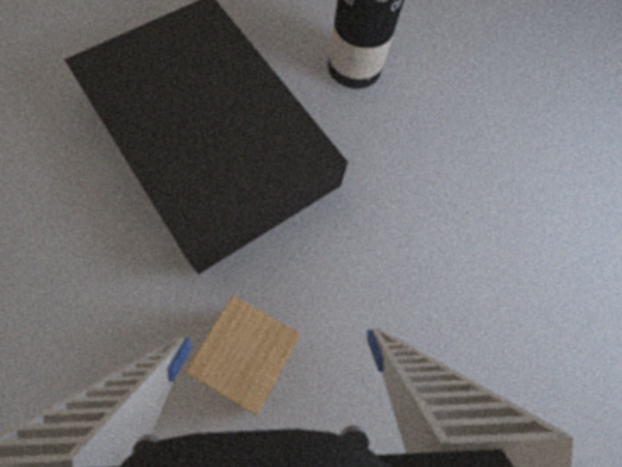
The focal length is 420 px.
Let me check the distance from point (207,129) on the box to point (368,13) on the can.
~152 millimeters.
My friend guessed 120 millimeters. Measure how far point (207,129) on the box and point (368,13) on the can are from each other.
~152 millimeters.
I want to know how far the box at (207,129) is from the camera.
~324 millimeters.
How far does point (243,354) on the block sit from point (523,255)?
~246 millimeters.
